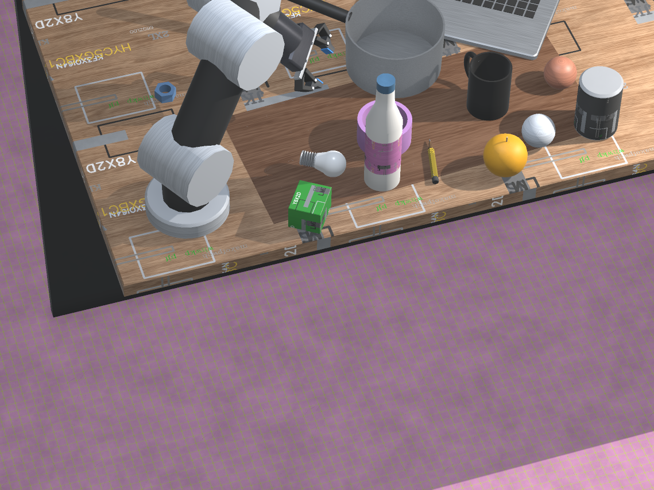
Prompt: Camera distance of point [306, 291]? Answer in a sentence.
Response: It's about 506cm away.

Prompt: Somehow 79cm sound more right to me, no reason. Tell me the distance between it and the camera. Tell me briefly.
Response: Maybe 506cm.

